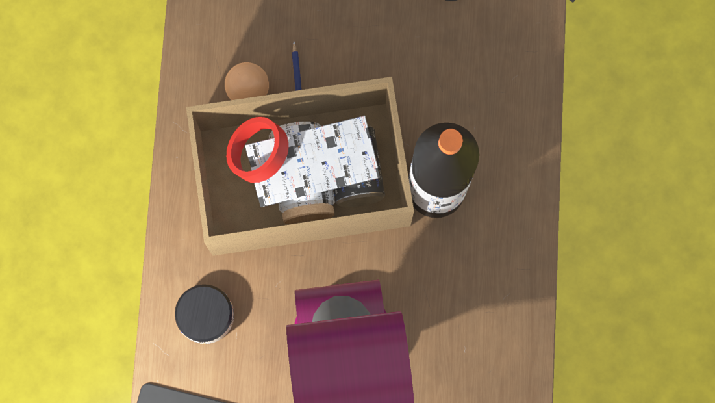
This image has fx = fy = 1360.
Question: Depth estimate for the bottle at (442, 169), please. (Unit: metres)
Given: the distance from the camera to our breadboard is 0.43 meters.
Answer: Measured from the camera, the bottle at (442, 169) is 1.79 meters away.

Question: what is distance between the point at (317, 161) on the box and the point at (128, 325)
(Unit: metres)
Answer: A string stretched from the point at (317, 161) on the box to the point at (128, 325) would measure 1.09 meters.

